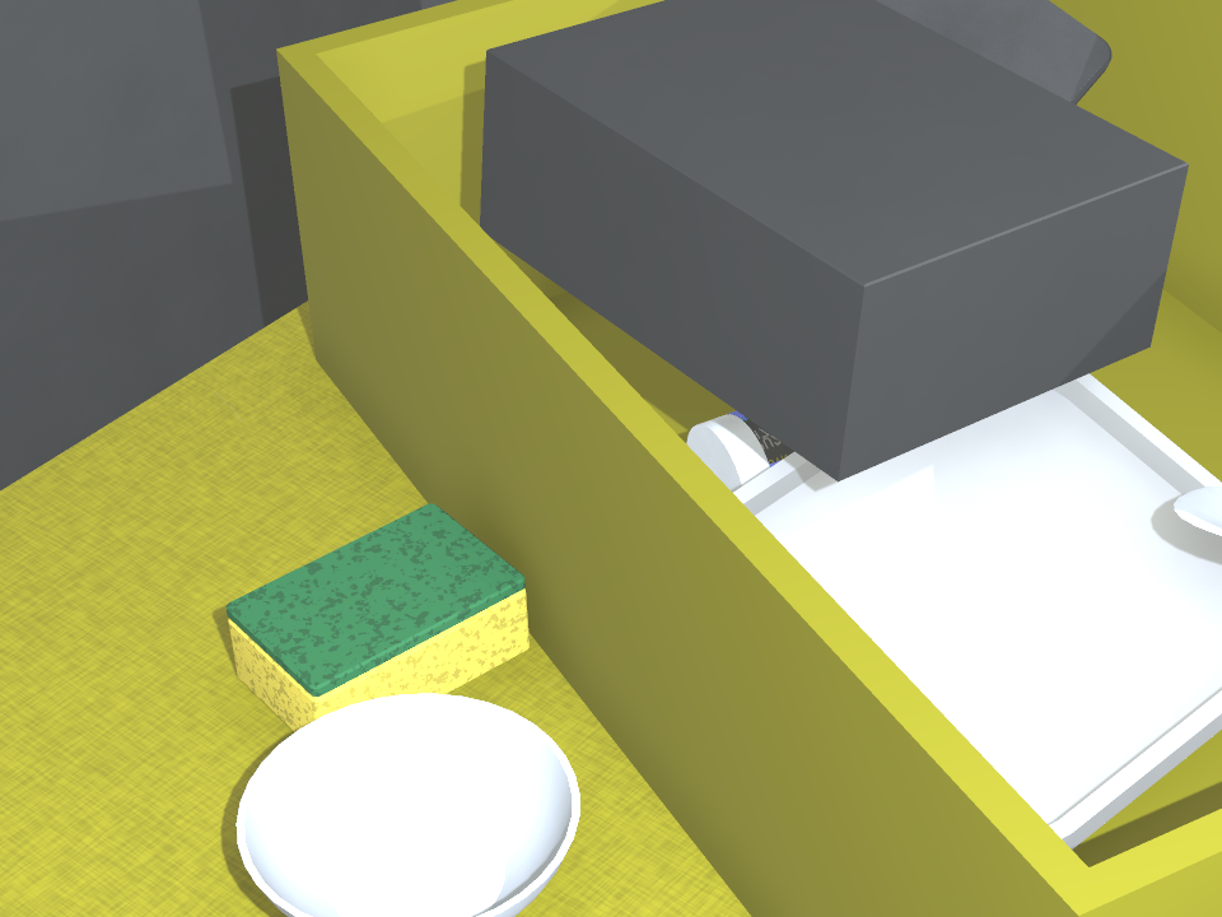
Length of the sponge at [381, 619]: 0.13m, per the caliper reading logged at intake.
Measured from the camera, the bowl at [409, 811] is 1.1m away.
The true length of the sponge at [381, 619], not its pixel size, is 0.13m.
